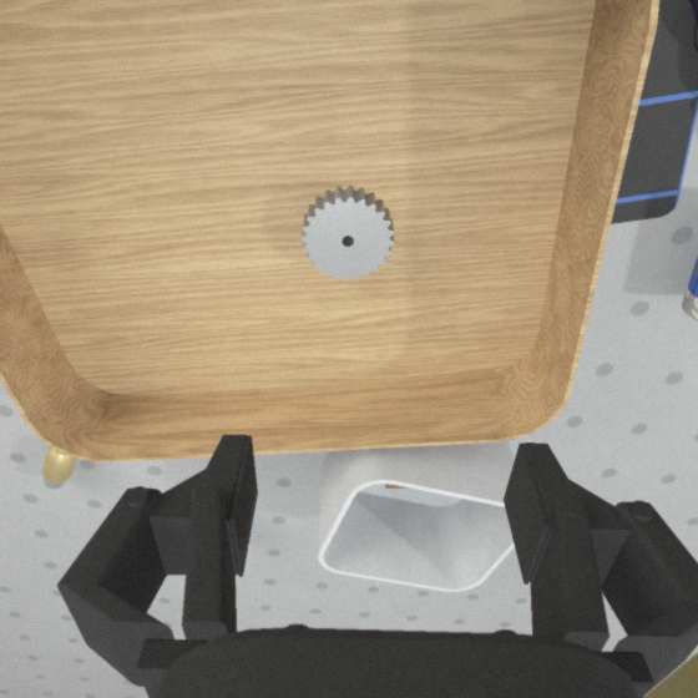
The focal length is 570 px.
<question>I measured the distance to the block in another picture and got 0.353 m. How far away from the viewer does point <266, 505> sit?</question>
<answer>Somewhere near 0.473 m.</answer>
